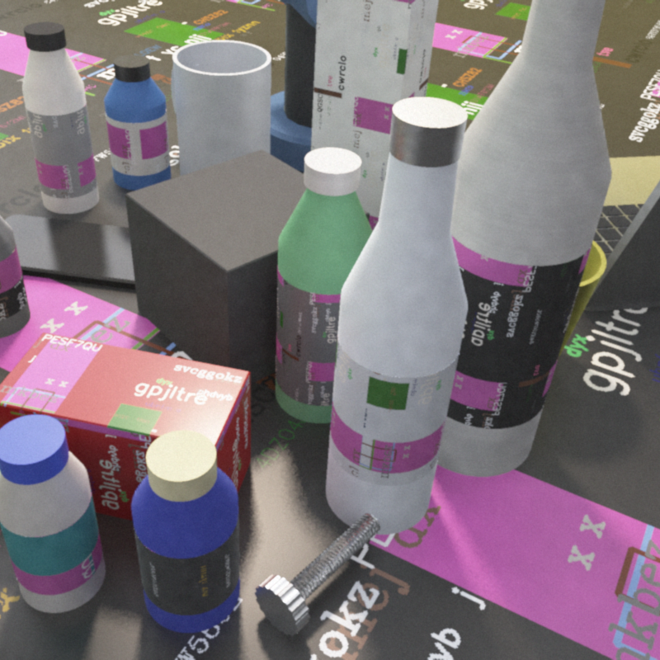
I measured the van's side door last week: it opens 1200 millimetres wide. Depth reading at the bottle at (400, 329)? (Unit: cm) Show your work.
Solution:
Actual size: about 5.8 cm
Edge pixels: (340, 303), (464, 327)
Size in the image = sqrt((464 - 340)^2 + (327 - 303)^2) = 126 px
Focal length: about 810 px
Distance from the camera = focal length * actual size / size in the image = 810 * 5.8 / 126 = 37.3 cm
